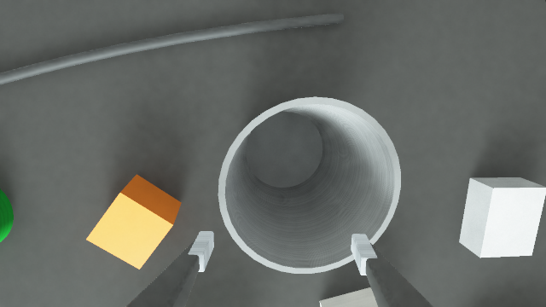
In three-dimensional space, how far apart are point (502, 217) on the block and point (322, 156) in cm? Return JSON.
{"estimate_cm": 13.7}
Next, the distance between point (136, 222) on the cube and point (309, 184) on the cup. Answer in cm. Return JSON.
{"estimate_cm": 11.2}
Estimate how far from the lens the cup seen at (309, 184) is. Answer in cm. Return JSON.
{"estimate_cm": 23.3}
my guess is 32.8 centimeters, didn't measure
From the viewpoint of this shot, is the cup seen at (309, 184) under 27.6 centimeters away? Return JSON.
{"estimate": true}
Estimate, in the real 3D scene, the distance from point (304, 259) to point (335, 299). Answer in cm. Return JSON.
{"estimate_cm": 12}
